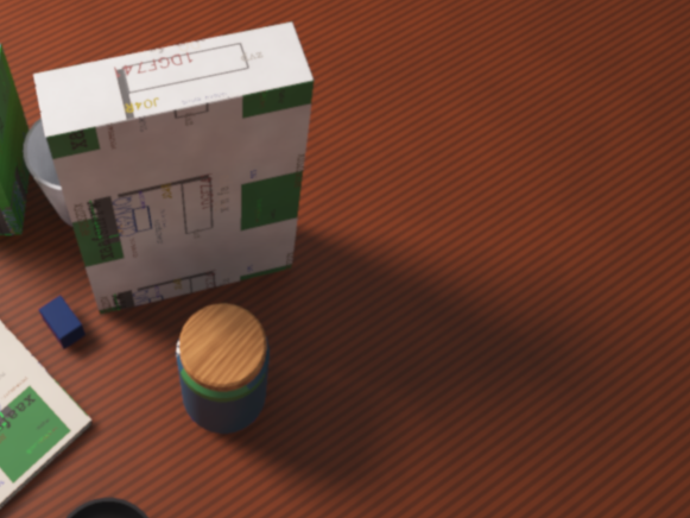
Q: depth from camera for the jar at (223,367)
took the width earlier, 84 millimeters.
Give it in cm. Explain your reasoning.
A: Real span = 8.4 cm (given)
Endpoints: (178, 368), (267, 368)
Apparent span = 267 - 178 = 89 px
Focal length: about 980 px
Depth = focal length * real span / apparent span = 980 * 8.4 / 89 = 92.5 cm
